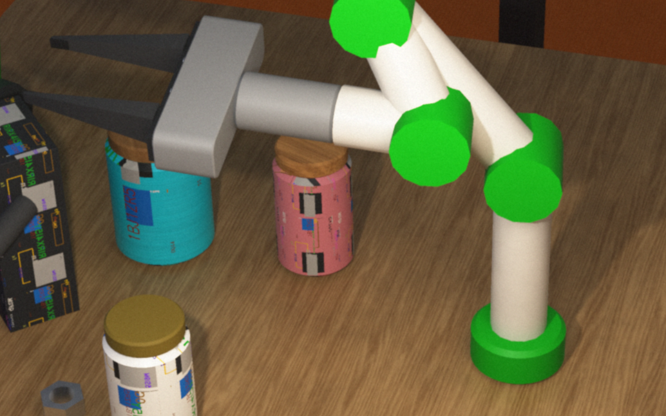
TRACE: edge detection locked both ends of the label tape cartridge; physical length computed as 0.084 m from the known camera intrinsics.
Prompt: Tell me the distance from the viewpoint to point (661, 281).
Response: Approximately 1.7 m.

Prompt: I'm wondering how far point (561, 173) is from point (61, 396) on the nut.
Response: The distance is about 0.4 m.

